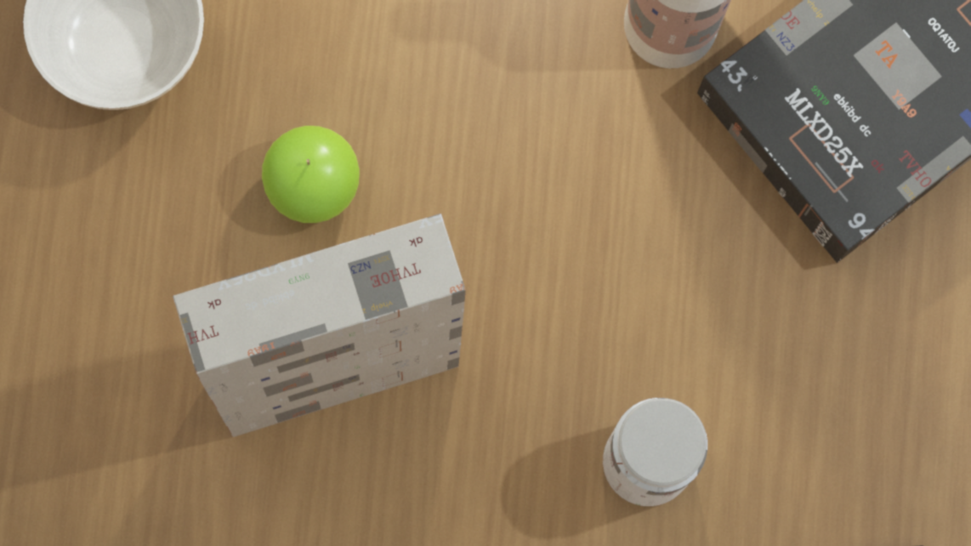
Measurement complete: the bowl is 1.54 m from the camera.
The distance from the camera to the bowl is 1.54 m.
